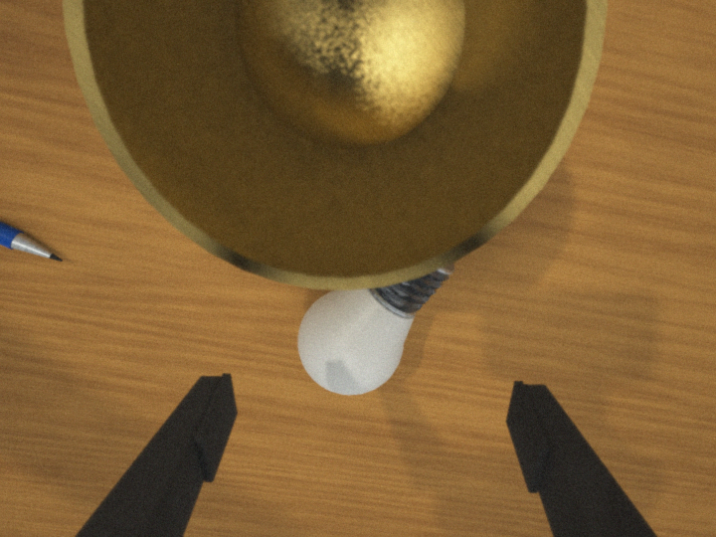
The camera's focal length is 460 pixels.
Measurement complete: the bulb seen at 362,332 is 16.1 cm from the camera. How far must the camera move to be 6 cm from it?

10.1 cm

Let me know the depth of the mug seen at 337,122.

15.7 cm

